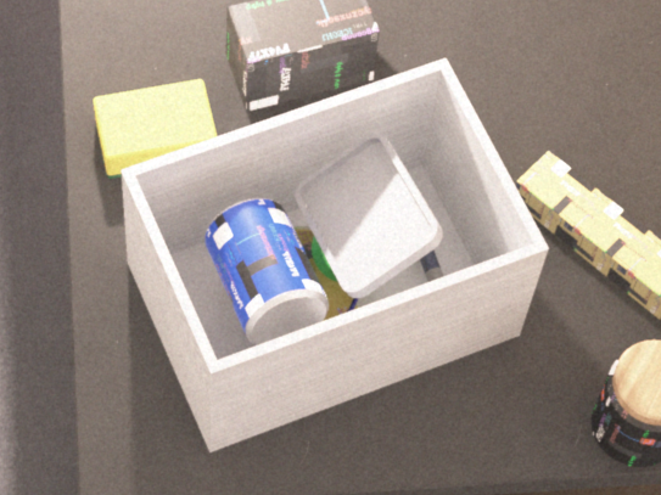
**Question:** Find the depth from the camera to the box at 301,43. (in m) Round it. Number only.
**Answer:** 1.9

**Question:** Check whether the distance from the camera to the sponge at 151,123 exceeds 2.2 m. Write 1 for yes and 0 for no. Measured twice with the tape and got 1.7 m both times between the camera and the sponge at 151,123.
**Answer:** 0

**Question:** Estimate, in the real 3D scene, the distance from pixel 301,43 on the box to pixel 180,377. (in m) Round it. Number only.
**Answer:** 0.3

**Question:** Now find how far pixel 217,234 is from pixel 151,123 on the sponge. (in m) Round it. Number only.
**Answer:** 0.2

